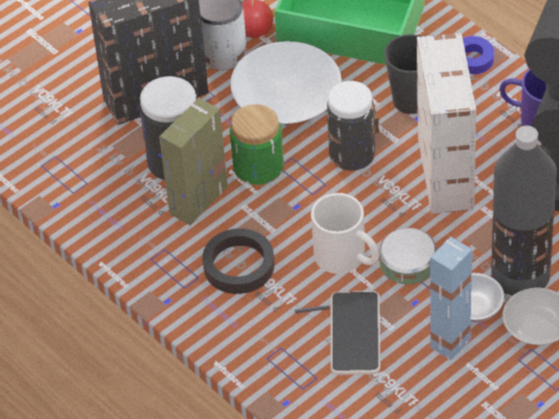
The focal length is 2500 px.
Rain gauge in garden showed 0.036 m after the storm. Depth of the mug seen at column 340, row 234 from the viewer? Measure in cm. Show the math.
Actual size ~ 11.6 cm
Edges: (327, 195), (351, 270)
Size in the image = sqrt((351 - 327)**2 + (270 - 195)**2) = 79 px
Depth = focal length * actual size / size in the image = 2500 * 11.6 / 79 = 367.1 cm
